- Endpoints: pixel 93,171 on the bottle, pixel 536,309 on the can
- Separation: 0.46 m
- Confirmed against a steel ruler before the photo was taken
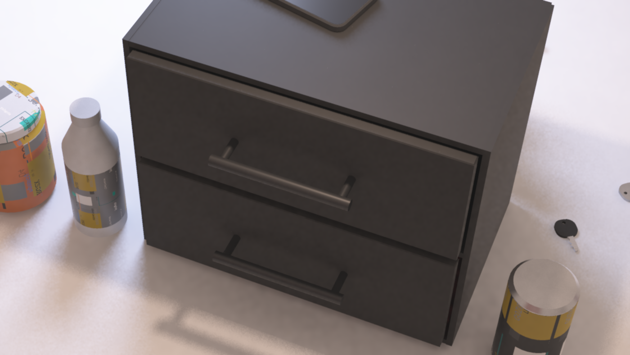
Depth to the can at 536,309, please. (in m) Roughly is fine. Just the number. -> 1.1
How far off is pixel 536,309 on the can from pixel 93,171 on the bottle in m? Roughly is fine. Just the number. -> 0.46
